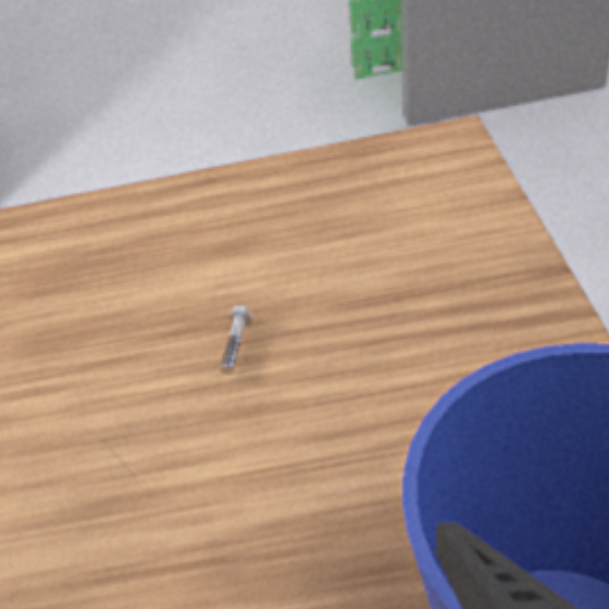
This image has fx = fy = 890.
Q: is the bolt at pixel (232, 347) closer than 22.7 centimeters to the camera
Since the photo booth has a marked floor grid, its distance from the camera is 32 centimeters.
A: No
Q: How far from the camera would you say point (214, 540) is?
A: ~27.1 centimeters
